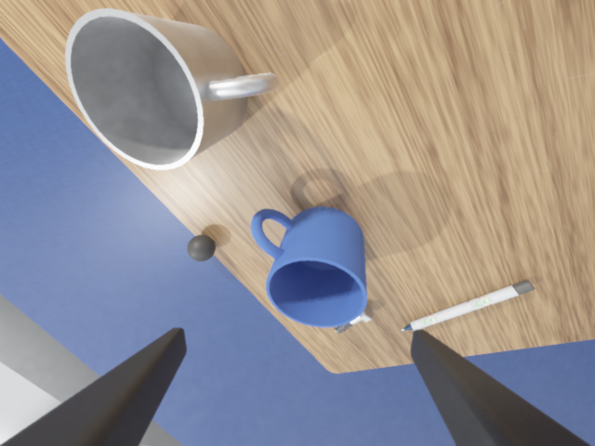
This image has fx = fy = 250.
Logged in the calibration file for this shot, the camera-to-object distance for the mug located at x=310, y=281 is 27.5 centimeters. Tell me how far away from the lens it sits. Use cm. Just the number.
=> 27.5
